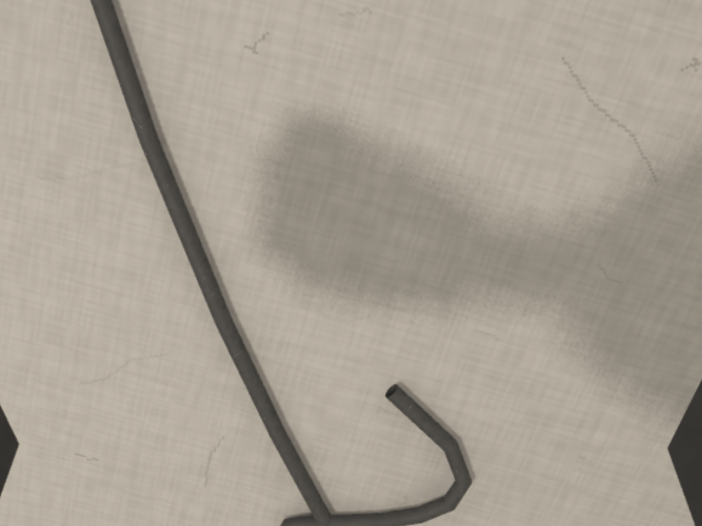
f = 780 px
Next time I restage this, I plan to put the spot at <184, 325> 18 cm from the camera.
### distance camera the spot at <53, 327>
Around 22.8 cm

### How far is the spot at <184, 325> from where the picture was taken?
Around 22.6 cm

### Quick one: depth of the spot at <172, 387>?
Around 23.5 cm

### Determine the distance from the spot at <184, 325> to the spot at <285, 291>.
Around 3.2 cm

